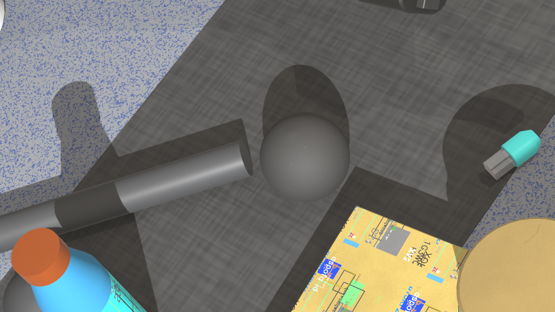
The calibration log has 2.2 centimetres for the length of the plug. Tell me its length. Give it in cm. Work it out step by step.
True span ≈ 2.2 cm, as given
So the length is 2.2 cm.
